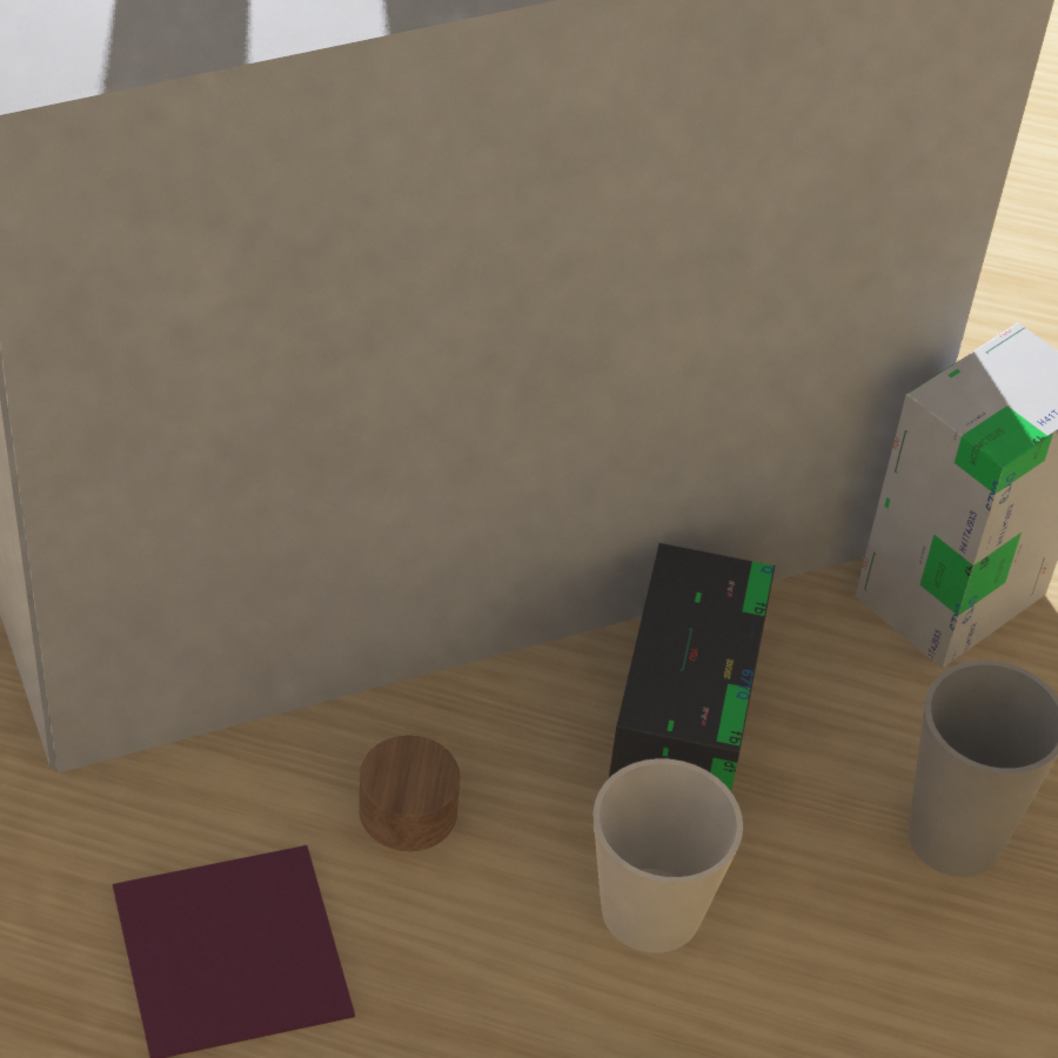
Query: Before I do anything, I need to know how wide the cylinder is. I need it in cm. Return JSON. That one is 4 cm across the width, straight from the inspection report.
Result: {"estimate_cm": 4}
